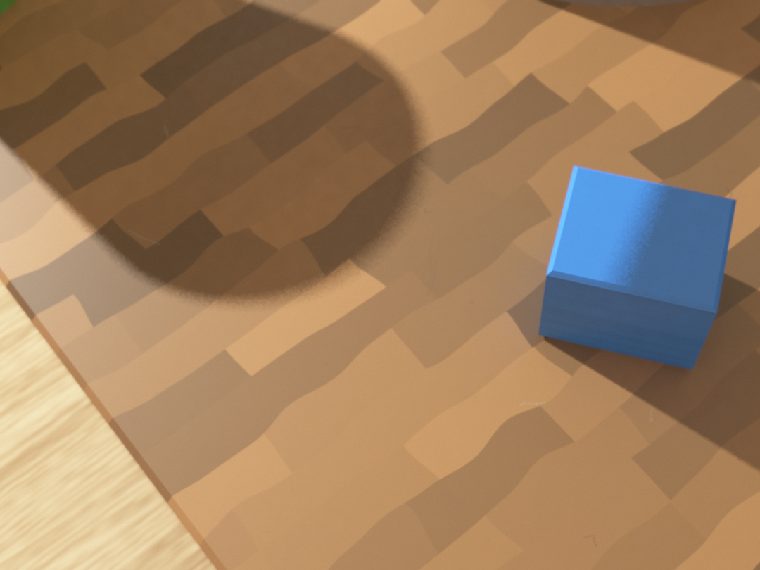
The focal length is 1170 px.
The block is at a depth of 0.297 metres.
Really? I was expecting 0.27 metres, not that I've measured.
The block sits 0.297 metres from the camera.
